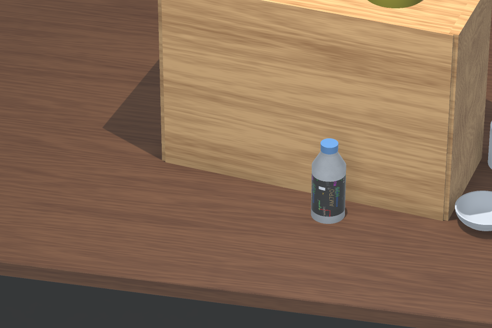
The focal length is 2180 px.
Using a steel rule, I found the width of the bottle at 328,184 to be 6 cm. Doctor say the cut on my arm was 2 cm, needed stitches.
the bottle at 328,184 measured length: 16 cm
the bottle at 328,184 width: 6 cm
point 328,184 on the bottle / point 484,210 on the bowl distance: 30 cm
